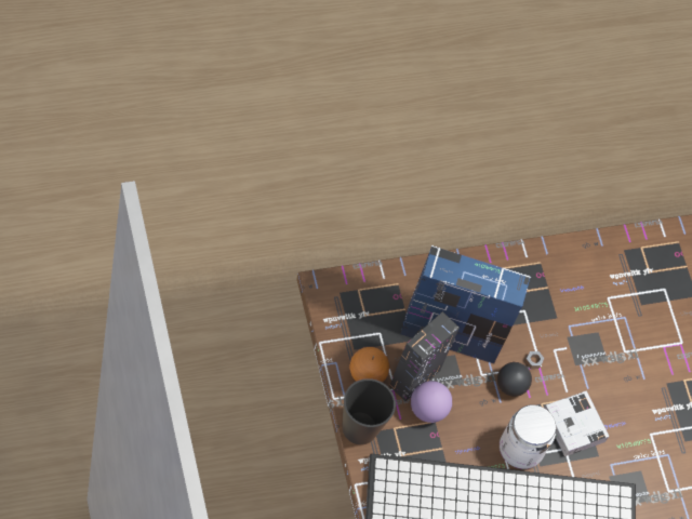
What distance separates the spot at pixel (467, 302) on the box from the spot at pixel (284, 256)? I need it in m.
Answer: Looks like 1.3 metres.
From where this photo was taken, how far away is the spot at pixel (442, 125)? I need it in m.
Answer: 4.91 metres from the camera.
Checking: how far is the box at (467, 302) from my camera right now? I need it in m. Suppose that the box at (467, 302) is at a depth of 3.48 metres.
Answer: You said it's 3.48 metres.
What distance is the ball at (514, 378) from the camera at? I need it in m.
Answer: Depth: 3.57 metres.
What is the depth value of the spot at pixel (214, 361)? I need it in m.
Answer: 4.61 metres from the camera.
